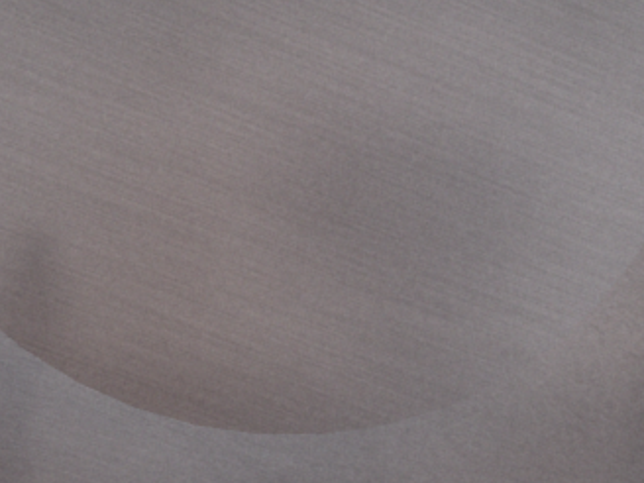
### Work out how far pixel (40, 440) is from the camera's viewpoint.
191 mm

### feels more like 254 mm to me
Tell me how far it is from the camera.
191 mm

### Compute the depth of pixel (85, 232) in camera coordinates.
173 mm

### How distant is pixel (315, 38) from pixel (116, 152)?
40 mm

